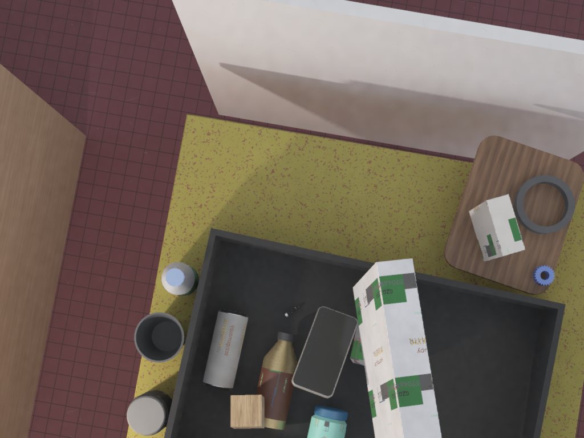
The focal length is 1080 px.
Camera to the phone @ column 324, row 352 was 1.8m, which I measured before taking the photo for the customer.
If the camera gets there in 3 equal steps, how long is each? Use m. 0.6
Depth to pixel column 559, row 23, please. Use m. 2.59
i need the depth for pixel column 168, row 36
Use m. 2.6
